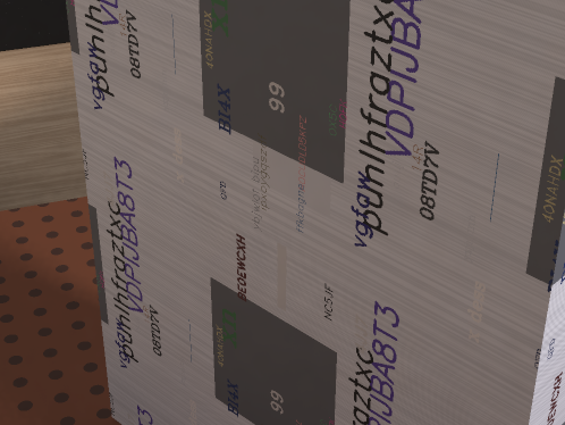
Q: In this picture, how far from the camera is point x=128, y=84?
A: 36.9 cm or so.
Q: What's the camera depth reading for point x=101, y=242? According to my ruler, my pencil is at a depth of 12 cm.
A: About 42.4 cm from the camera.
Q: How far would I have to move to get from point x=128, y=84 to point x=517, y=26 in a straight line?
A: Approximately 15.5 cm.
